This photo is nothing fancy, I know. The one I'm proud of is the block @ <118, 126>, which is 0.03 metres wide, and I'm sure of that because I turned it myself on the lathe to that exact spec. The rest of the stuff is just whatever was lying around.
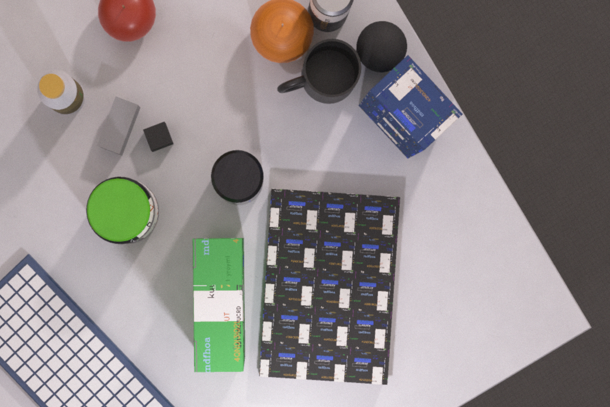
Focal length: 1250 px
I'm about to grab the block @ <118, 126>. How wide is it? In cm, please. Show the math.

True size ≈ 3.0 cm (as stated)
Answer: 3.0 cm
